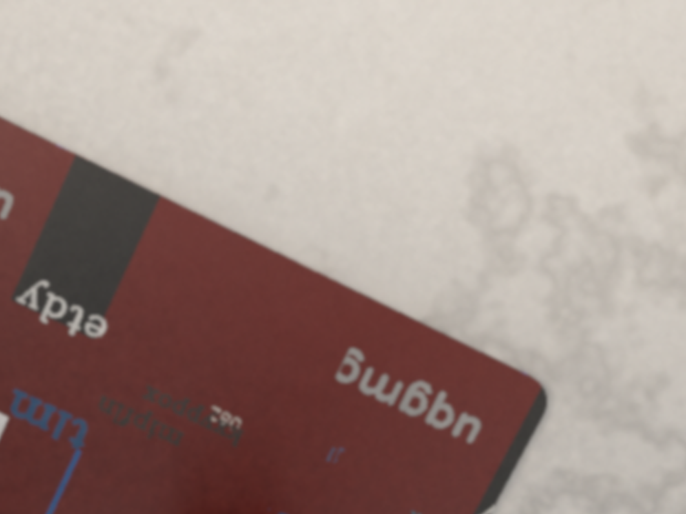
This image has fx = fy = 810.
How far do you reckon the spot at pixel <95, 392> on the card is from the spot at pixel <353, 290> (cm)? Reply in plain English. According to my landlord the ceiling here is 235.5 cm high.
That's roughly 3.1cm.
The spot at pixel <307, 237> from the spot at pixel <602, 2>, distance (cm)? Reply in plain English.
They're about 4cm apart.
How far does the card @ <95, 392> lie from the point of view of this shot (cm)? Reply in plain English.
8.9cm, roughly.
